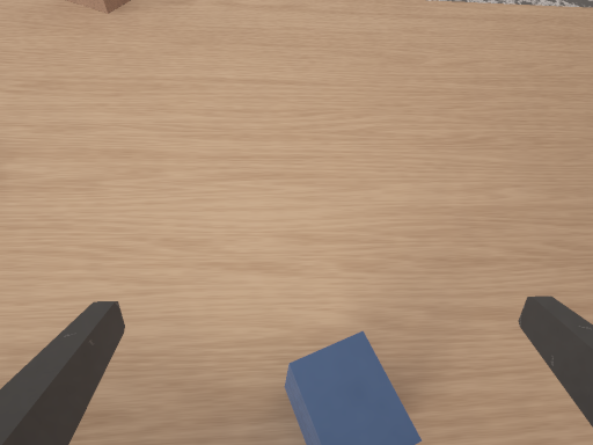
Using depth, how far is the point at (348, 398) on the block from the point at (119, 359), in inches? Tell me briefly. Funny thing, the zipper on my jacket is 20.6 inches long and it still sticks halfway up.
It's about 4.8 inches.
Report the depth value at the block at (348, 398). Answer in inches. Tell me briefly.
Close to 5.3 inches.
